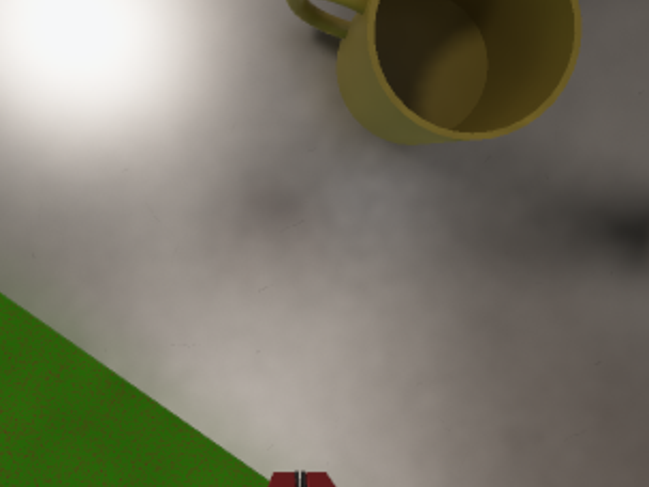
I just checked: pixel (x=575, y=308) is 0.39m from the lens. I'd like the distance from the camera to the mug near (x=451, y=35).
The range from the camera to the mug near (x=451, y=35) is 0.357m.
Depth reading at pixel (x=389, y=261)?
The depth of pixel (x=389, y=261) is 0.375m.
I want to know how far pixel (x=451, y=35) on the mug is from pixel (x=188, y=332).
The straight-line distance between pixel (x=451, y=35) on the mug and pixel (x=188, y=332) is 0.225m.
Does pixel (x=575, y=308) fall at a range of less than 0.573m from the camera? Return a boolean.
true
